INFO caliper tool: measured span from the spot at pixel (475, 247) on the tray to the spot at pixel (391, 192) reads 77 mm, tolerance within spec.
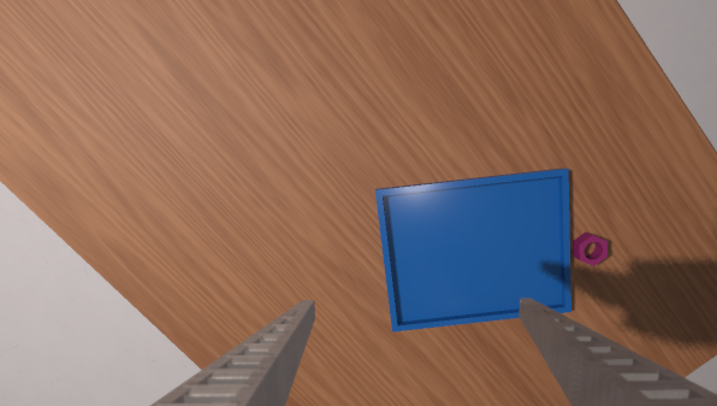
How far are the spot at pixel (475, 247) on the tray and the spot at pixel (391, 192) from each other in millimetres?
77 mm
